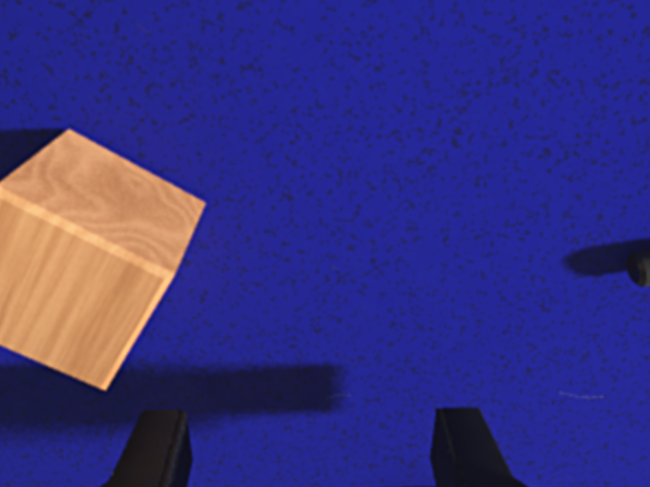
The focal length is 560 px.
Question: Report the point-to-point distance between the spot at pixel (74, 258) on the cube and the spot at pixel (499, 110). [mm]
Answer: 87 millimeters

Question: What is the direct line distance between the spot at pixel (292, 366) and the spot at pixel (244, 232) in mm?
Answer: 41 millimeters

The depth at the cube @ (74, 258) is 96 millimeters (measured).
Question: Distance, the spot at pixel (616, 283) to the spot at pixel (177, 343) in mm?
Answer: 110 millimeters

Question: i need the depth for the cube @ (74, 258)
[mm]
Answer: 96 millimeters

